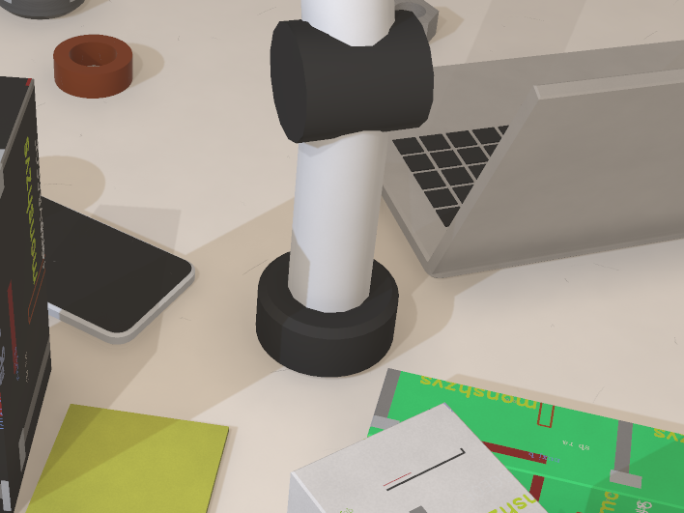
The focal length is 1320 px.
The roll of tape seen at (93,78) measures 5.1 centimeters across.
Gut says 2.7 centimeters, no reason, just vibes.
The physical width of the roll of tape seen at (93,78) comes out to 5.1 centimeters.
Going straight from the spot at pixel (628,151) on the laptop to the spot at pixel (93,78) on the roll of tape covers 37.8 centimeters.
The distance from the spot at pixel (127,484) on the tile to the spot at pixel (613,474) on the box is 22.7 centimeters.
